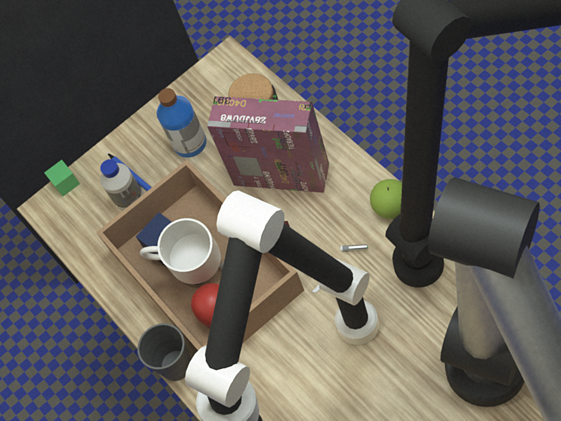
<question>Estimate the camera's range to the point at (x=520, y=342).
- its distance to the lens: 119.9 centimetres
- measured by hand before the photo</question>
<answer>119.9 centimetres.</answer>
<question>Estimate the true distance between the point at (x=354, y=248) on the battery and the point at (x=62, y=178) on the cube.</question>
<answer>54.9 centimetres.</answer>
